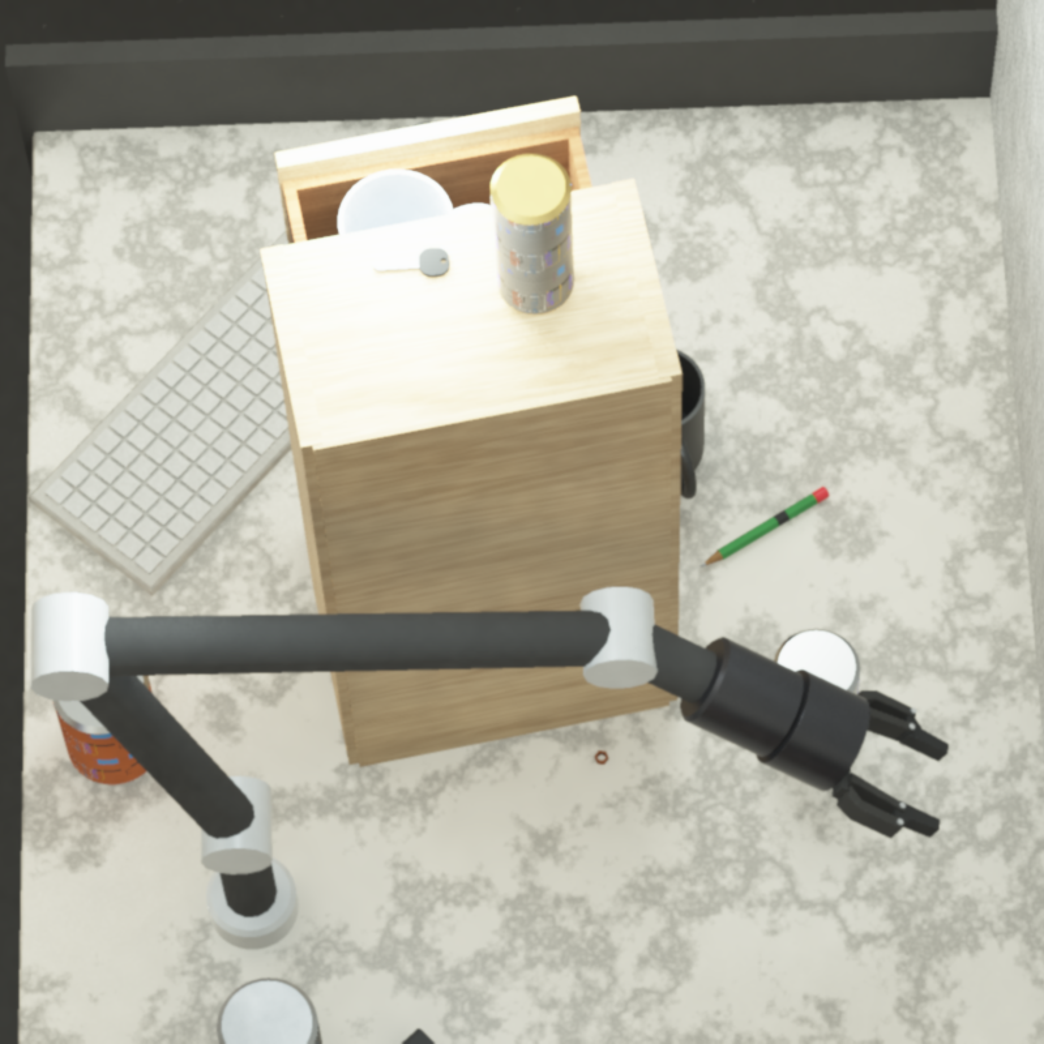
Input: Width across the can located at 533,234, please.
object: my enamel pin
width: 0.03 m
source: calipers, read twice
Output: ~0.05 m
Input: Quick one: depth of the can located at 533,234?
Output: ~3.13 m
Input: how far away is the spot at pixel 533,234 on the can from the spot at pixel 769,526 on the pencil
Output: ~0.69 m
